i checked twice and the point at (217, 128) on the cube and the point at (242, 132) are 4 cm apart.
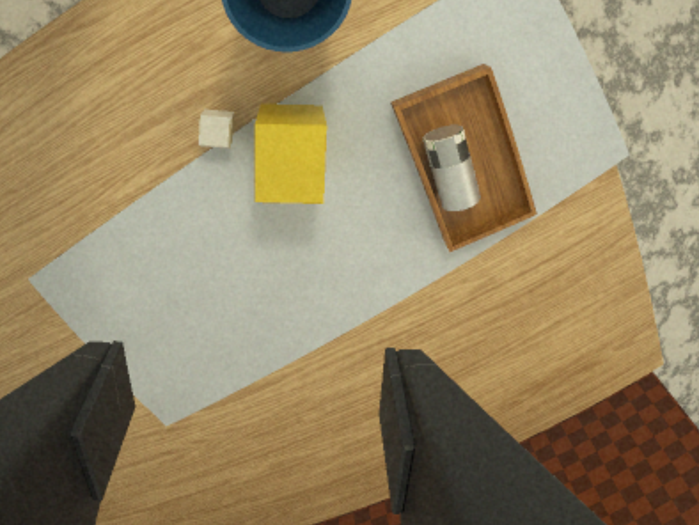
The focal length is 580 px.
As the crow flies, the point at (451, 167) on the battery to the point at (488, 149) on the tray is 7 cm.
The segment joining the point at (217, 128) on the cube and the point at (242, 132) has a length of 4 cm.
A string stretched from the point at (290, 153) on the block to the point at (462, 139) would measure 18 cm.
